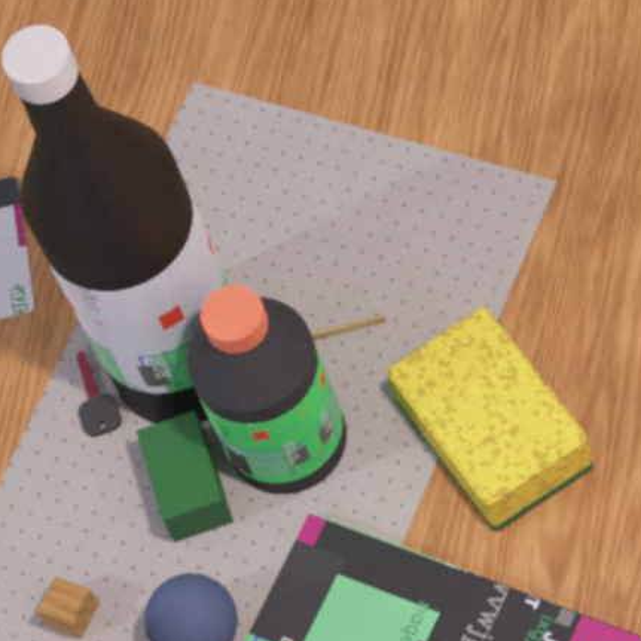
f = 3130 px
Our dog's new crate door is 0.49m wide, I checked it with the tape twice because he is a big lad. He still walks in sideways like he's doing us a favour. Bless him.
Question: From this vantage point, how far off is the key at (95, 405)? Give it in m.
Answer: approximately 1.63m

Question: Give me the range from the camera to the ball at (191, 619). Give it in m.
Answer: approximately 1.52m

